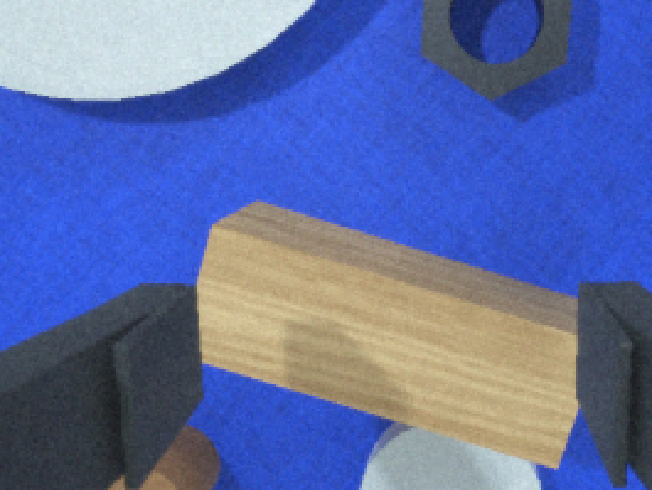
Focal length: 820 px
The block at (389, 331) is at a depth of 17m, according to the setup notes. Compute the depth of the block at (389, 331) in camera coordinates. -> That 17m doesn't fit this picture. I'd estimate 0.205m.
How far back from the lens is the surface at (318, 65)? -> 0.239m
